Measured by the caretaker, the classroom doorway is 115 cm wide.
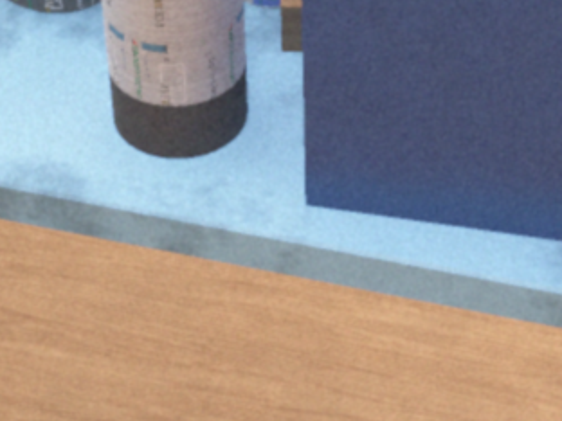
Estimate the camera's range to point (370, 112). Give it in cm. 121 cm
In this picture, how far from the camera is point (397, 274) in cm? 125 cm
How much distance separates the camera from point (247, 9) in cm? 139 cm
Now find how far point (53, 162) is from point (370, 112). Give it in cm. 19 cm
